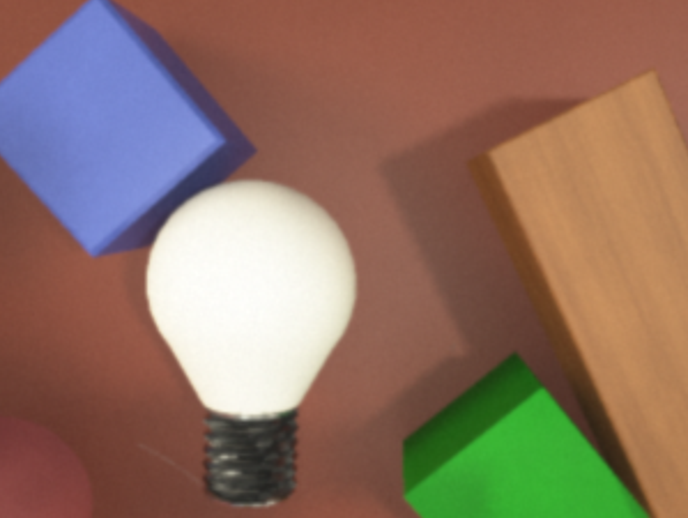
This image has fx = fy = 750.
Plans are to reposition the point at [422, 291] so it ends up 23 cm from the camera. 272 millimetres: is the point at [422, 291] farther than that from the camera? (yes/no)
no
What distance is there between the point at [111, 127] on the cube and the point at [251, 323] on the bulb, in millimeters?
56
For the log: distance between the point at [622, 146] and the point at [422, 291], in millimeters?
79
